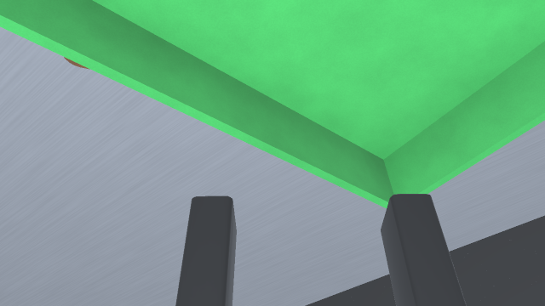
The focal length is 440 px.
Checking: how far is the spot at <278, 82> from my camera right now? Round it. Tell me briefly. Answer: Around 12 inches.
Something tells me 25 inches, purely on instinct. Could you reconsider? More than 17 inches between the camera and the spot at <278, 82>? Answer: No.
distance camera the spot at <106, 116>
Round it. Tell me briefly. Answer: I'd estimate 12 inches.
